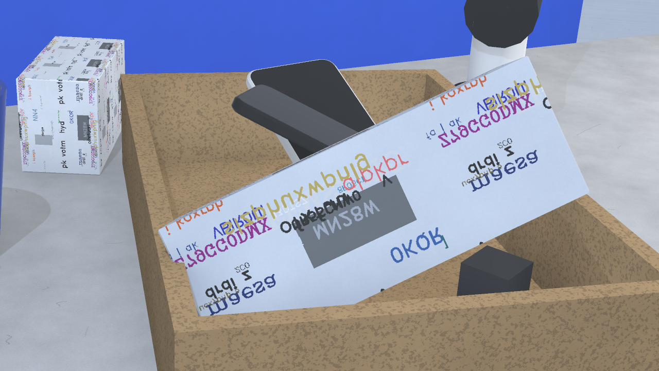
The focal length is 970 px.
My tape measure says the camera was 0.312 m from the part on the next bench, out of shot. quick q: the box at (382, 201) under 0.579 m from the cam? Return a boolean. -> true
